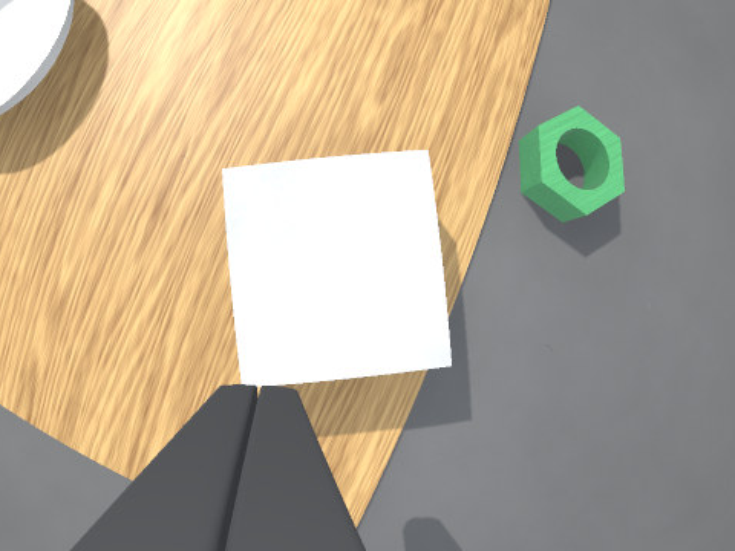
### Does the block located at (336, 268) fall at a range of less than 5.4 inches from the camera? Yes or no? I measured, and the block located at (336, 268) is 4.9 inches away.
yes

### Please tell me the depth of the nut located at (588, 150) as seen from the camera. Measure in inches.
6.3 inches

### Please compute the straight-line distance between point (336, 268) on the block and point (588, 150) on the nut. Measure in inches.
4.2 inches

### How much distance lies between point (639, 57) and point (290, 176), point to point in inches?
6.6 inches

